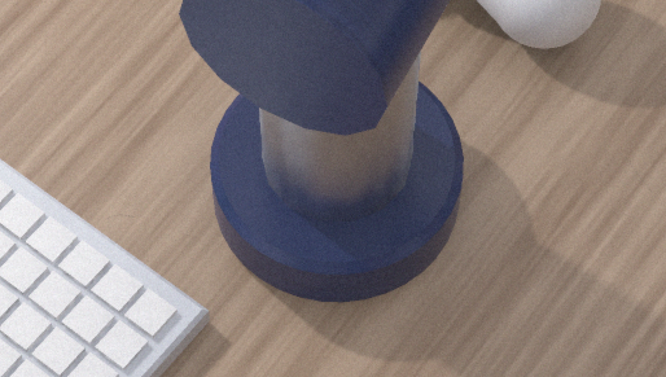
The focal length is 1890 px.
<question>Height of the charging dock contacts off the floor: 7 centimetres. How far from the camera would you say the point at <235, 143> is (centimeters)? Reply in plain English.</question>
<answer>Somewhere near 83 centimetres.</answer>
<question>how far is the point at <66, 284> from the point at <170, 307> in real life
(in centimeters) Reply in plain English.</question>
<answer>Approximately 5 centimetres.</answer>
